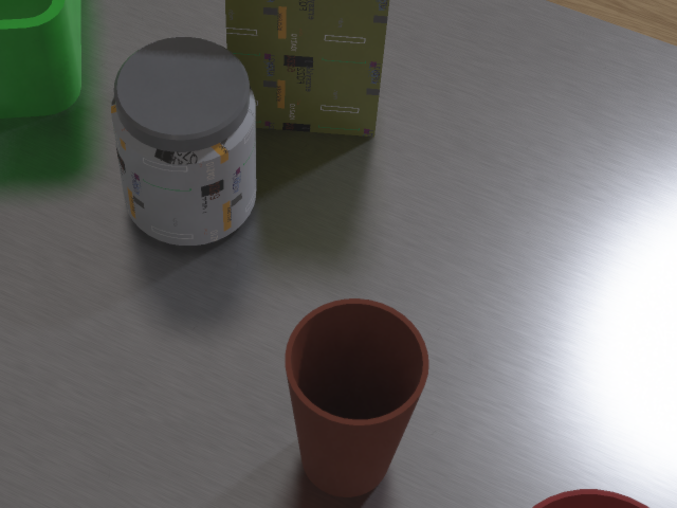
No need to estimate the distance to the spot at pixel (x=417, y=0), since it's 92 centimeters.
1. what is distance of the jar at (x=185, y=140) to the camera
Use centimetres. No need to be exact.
71 centimeters
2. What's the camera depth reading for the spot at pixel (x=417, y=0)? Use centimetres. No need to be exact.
92 centimeters
